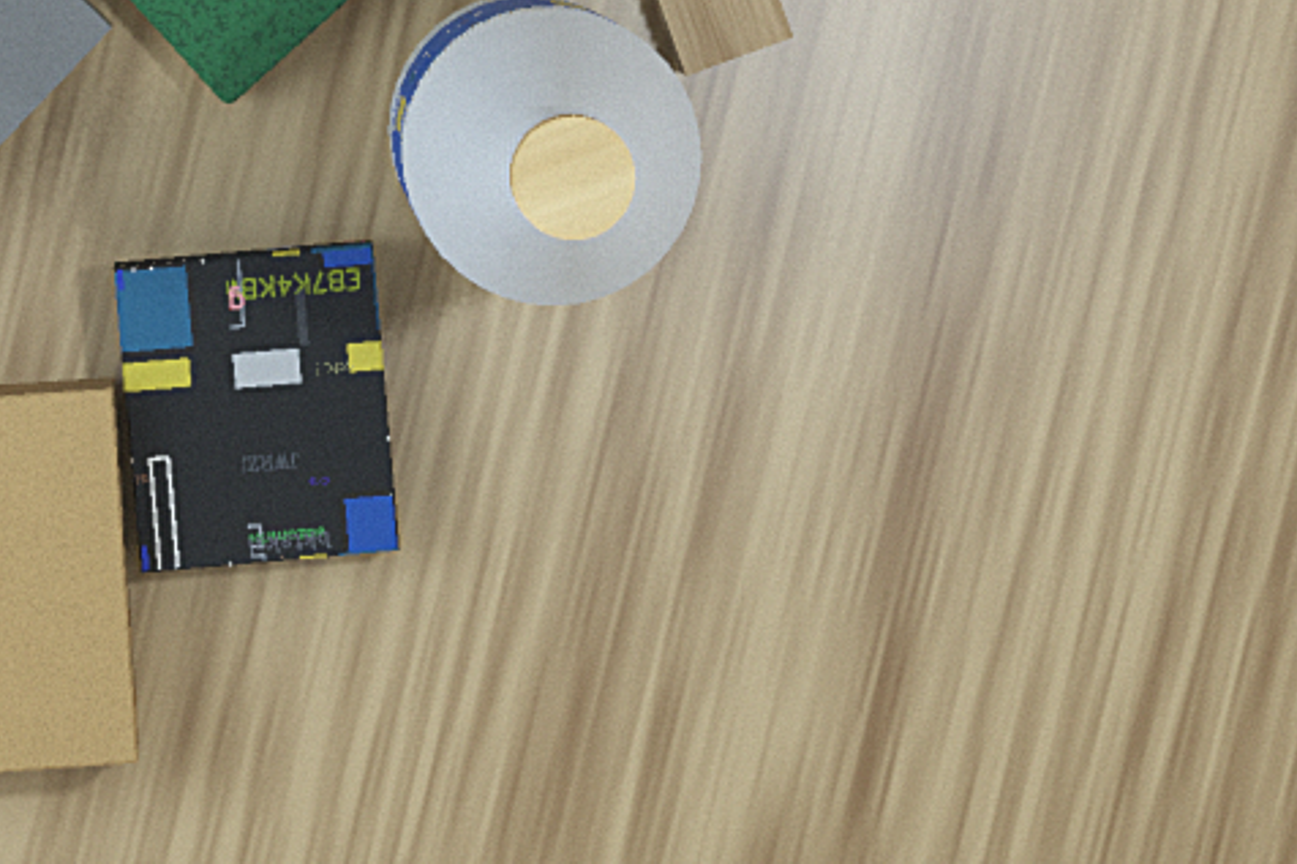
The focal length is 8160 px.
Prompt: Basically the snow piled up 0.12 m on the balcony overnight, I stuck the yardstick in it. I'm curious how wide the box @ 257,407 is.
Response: Maybe 0.07 m.

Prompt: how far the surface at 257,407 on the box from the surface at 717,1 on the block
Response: It's about 0.17 m.

